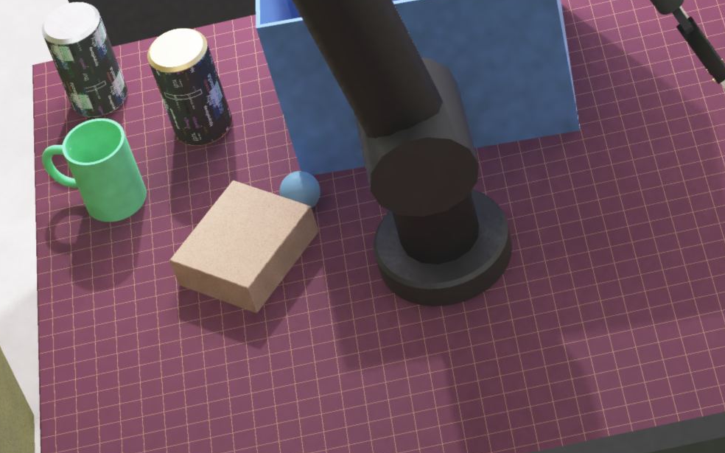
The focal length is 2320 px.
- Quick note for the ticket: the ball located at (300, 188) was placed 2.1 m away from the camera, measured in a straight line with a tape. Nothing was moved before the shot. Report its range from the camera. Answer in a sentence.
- The camera is 2.1 m from the ball located at (300, 188).
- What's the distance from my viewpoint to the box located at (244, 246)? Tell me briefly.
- 2.06 m from the camera.
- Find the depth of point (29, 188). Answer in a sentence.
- The camera is 3.01 m from point (29, 188).
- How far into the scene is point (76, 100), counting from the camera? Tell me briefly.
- 2.25 m.
